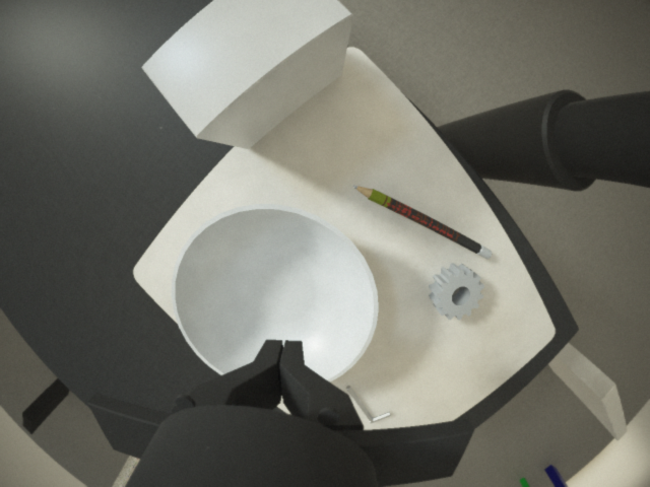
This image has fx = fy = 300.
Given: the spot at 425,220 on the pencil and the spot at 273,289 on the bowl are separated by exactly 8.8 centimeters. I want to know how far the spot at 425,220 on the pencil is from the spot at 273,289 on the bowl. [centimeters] 8.8
